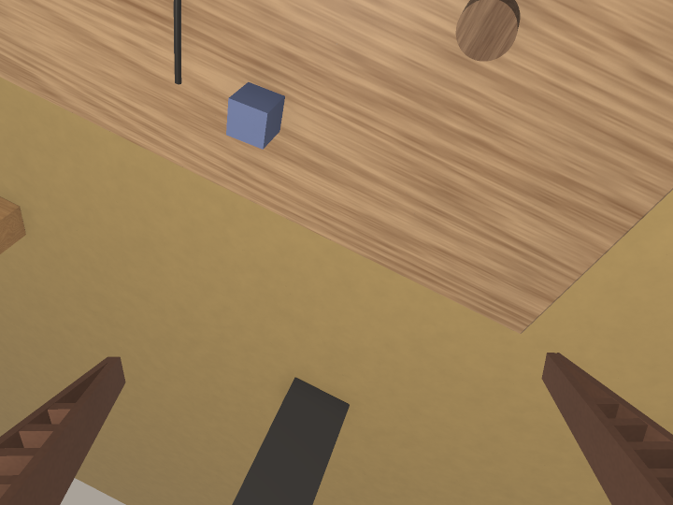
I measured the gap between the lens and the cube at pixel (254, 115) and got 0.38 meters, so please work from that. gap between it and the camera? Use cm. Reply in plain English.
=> That's 38 cm.
